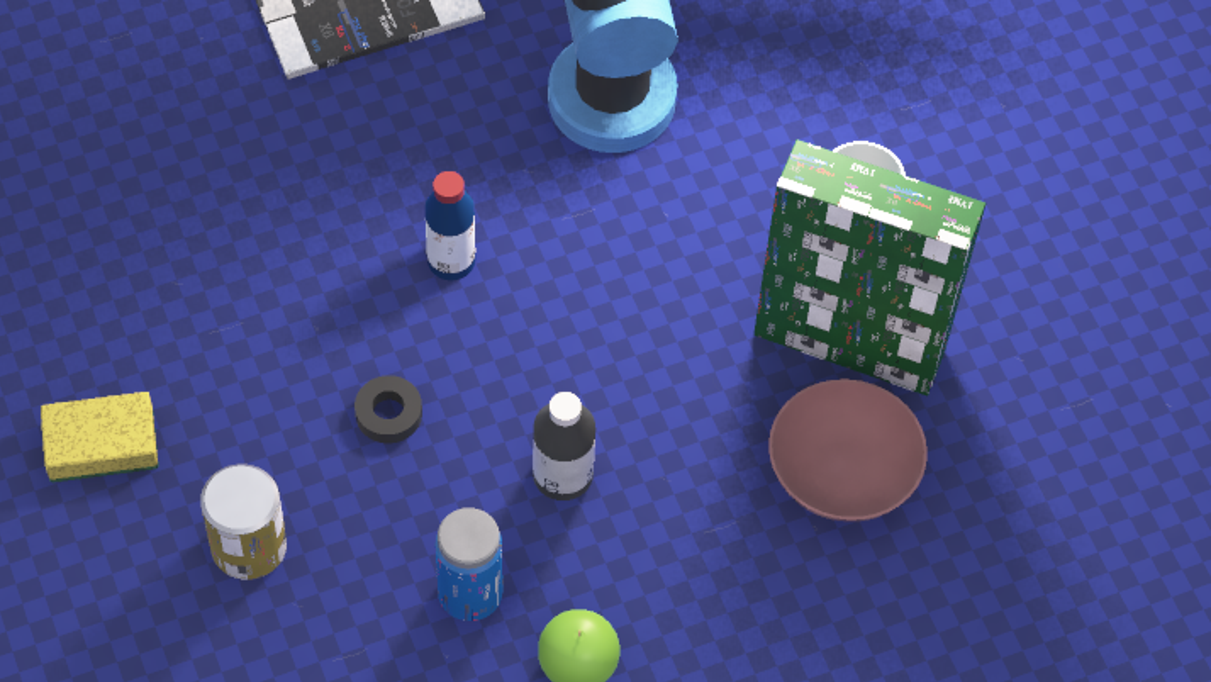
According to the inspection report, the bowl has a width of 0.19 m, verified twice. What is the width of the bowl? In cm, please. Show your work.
True span = 19.0 cm (your figure)
So the width is 19.0 cm.
